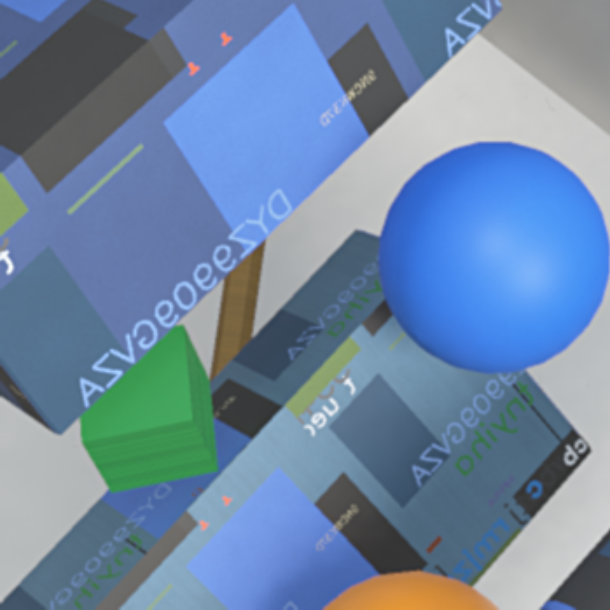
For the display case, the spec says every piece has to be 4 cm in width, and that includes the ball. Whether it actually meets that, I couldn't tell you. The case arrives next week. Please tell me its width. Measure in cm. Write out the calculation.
Depth ≈ 57.7 cm
Opposite edges: (412, 339), (575, 175)
Size in pixels = √((575 − 412)² + (339 − 175)²) = 231 px
Focal length ≈ 2410 px
Actual size = depth × size in pixels ÷ focal length = 57.7 × 231 ÷ 2410 = 5.5 cm
